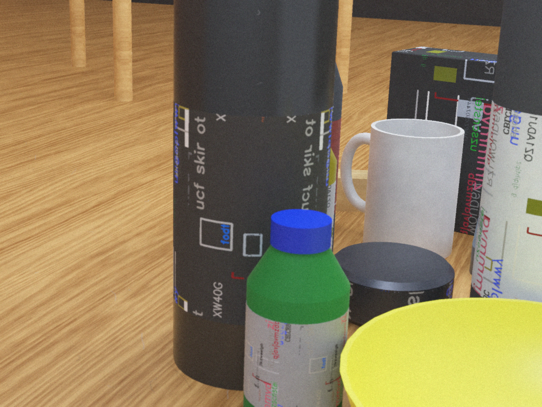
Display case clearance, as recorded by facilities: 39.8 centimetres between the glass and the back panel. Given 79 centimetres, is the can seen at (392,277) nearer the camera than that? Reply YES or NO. YES
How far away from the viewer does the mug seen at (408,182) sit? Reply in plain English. 64.5 centimetres, roughly.
